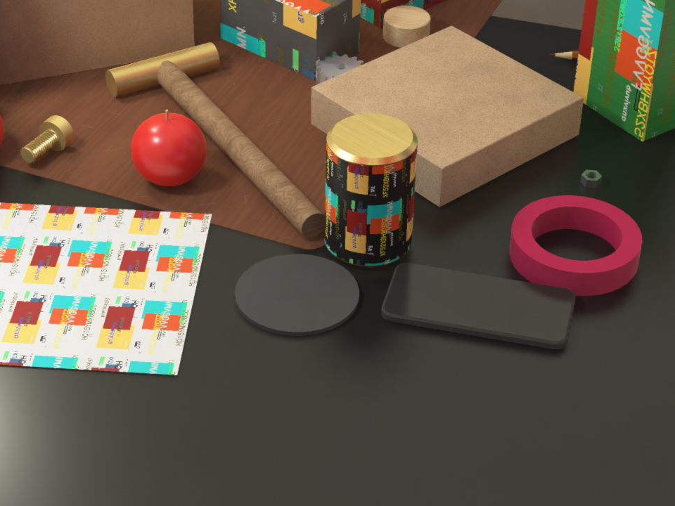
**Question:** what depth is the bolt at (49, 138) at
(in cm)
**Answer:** About 144 centimeters

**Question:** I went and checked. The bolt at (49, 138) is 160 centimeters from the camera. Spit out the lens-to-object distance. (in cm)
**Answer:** 160 centimeters

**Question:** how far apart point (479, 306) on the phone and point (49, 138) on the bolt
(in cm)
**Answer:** About 48 centimeters

